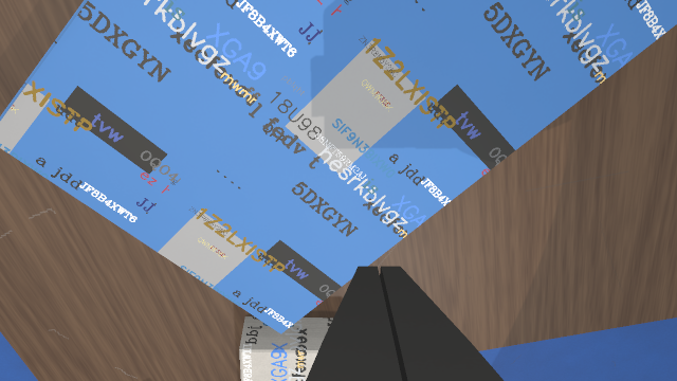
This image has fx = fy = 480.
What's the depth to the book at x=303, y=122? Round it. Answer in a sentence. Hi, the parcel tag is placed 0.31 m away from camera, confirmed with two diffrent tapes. It's roughly 0.15 m from the lens.
